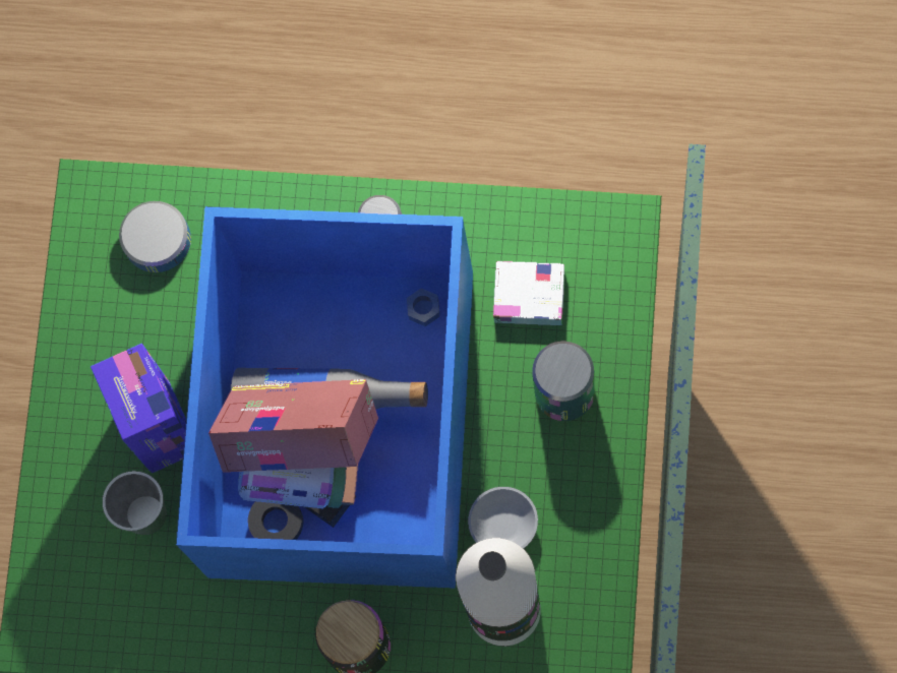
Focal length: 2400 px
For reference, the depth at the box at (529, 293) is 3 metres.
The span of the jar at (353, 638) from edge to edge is 0.08 metres.
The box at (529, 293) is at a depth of 3 metres.
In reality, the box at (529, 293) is 0.08 metres wide.
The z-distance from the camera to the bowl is 2.96 metres.
